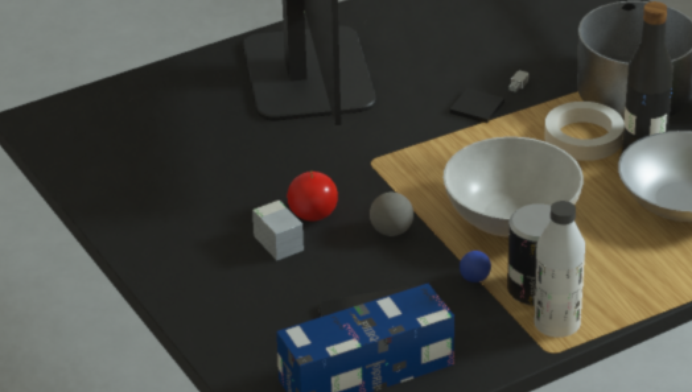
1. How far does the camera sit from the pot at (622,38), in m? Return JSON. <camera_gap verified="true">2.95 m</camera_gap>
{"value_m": 2.95}
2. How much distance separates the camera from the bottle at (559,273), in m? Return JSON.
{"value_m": 2.42}
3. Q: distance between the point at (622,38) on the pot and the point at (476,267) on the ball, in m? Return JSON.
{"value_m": 0.57}
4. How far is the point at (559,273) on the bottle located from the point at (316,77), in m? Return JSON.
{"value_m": 0.65}
